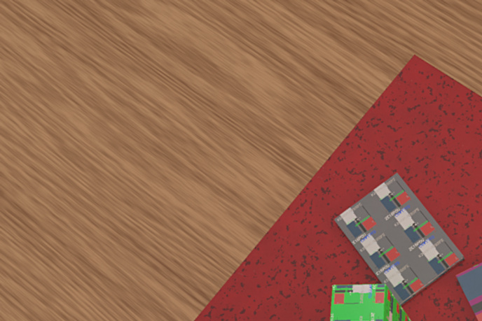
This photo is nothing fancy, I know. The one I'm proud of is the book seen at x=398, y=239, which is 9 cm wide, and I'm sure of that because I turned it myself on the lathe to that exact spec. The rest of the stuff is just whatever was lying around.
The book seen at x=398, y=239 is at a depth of 144 cm.
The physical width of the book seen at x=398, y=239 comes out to 9 cm.
